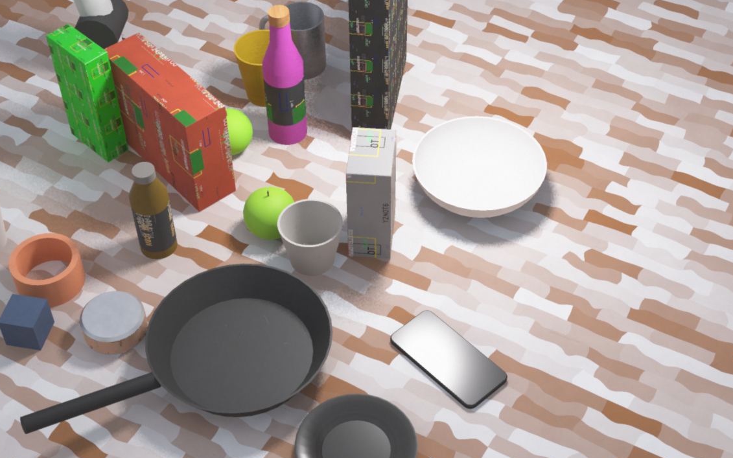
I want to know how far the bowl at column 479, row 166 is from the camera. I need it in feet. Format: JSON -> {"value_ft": 5.8}
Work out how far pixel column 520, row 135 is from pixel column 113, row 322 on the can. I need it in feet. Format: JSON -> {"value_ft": 2.1}
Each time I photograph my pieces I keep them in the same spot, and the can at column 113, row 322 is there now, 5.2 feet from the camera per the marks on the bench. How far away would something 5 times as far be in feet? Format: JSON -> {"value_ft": 26}
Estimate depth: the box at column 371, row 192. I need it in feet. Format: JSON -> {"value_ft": 5.3}
